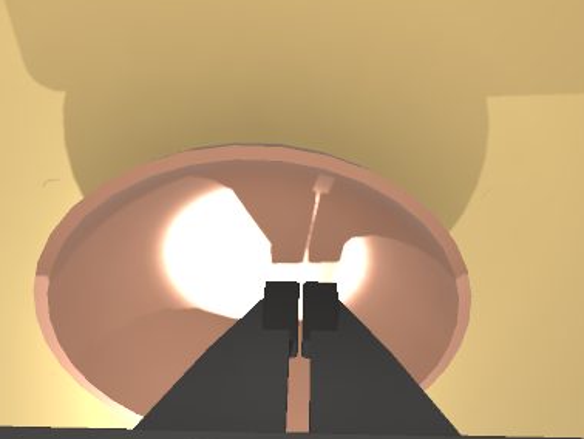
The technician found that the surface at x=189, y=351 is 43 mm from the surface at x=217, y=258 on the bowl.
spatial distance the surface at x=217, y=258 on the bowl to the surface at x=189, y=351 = 43 mm
